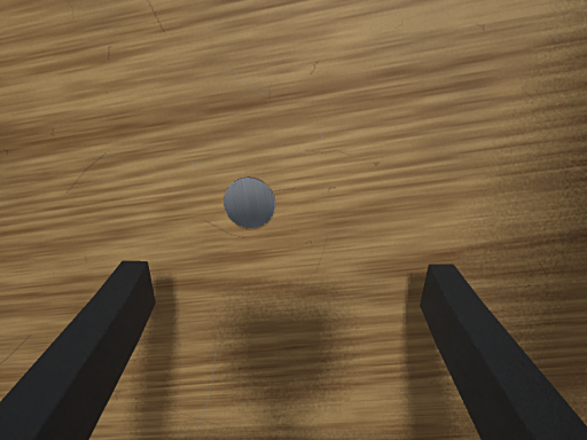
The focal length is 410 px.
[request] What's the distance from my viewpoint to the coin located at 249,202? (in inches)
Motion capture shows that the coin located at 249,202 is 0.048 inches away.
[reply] 0.048 inches can't be right. It looks like about 7 inches.
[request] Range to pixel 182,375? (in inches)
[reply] About 8.3 inches
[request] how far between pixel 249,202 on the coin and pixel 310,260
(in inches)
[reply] About 1.5 inches
